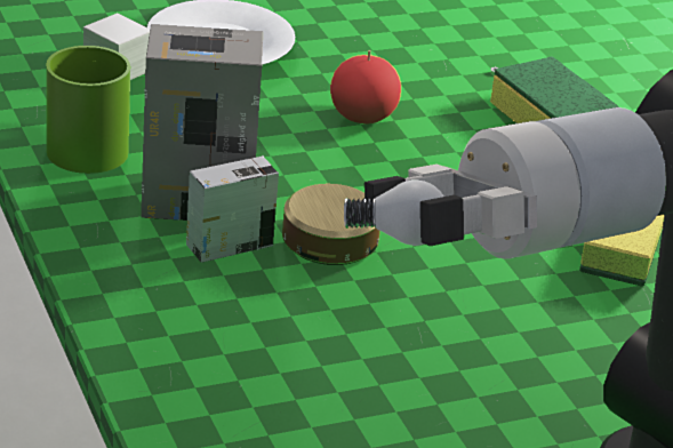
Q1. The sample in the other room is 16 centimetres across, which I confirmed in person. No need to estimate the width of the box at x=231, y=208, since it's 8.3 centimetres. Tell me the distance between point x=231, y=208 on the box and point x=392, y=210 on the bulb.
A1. 66.5 centimetres

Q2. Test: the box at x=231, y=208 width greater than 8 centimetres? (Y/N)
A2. Y

